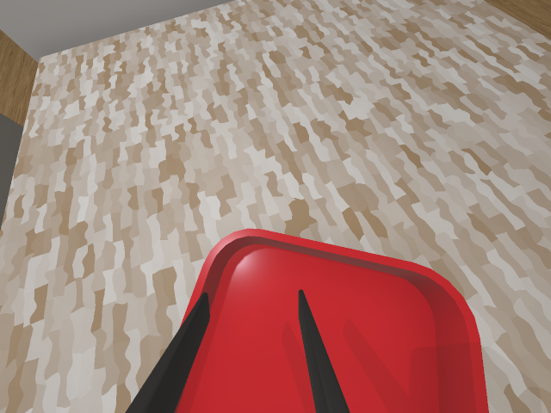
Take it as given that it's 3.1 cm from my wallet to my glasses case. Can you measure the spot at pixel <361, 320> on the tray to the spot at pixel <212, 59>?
About 45.8 cm
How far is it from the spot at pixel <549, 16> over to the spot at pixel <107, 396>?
About 294.1 cm
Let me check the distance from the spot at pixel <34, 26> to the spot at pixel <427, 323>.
About 76.9 cm
